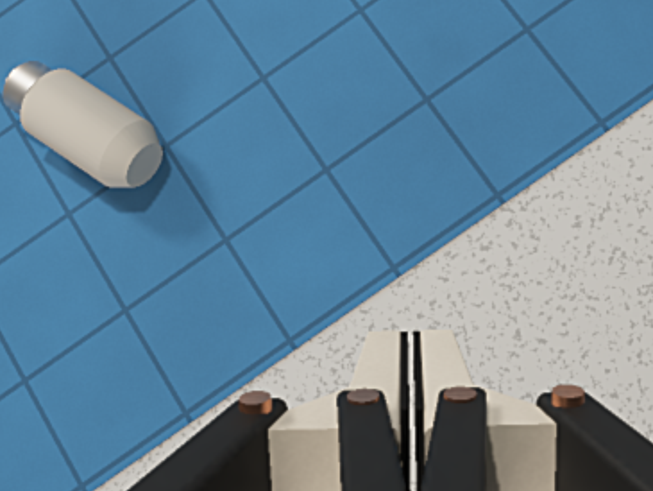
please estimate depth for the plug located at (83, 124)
The depth is 28 cm.
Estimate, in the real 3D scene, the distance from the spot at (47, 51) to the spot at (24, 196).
The distance is about 5.2 cm.
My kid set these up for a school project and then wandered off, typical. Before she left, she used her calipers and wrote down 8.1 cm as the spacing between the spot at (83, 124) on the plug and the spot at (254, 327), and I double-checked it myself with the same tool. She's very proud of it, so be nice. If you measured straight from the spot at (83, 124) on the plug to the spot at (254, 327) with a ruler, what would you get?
It comes to 8.1 cm.
